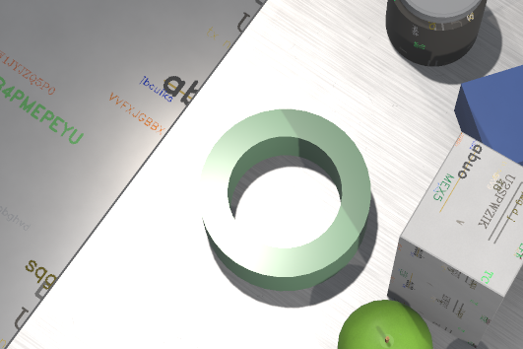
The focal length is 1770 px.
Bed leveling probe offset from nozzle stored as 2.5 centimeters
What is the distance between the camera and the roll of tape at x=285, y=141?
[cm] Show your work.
Physical size: about 11.3 cm
Endpoints: (199, 200), (369, 200)
Apparent size = 369 - 199 = 170 px
Depth = focal length * physical size / apparent size = 1770 * 11.3 / 170 = 117.7 cm
